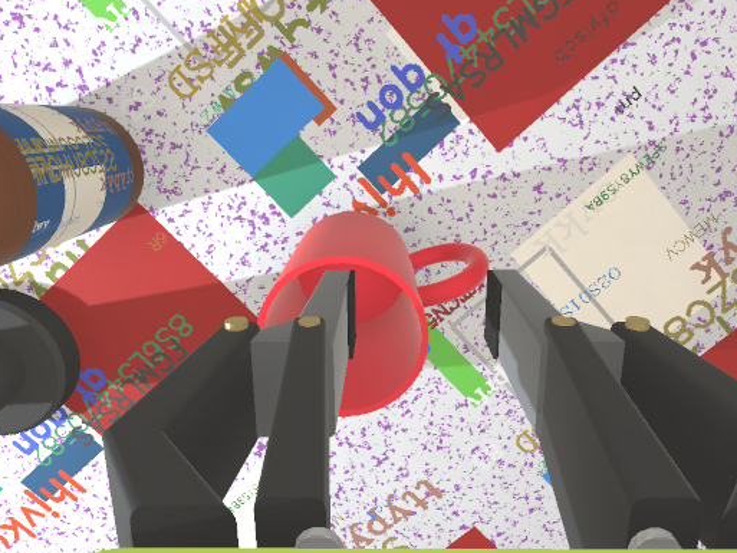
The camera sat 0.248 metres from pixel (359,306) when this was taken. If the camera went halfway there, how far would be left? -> 0.124 metres.
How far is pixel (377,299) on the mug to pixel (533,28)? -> 0.131 metres.
